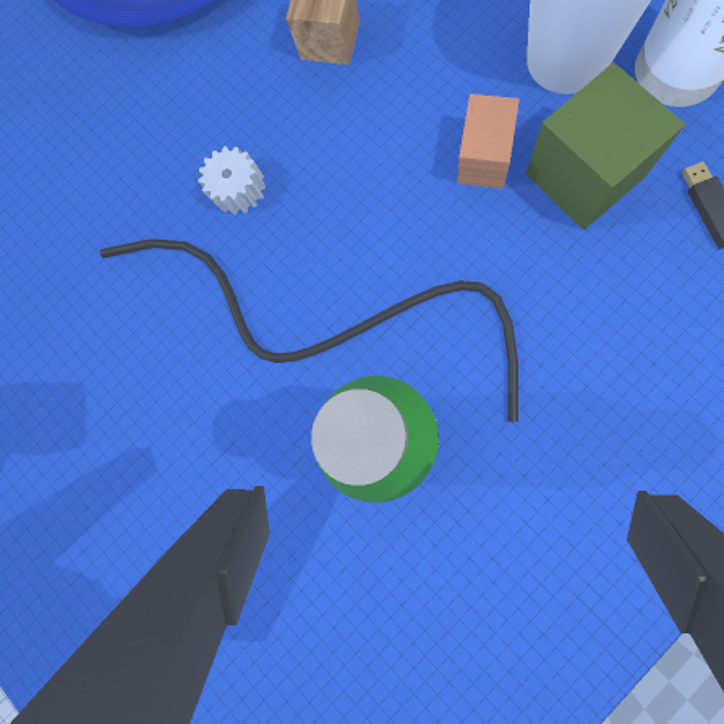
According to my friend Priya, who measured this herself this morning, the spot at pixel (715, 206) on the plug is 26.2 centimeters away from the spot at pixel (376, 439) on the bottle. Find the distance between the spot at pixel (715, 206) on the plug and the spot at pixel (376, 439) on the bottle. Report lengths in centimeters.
26.2 centimeters
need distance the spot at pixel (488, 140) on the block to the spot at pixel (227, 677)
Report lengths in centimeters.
34.1 centimeters
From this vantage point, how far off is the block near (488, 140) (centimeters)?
27.9 centimeters
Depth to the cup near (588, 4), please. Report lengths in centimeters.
23.5 centimeters
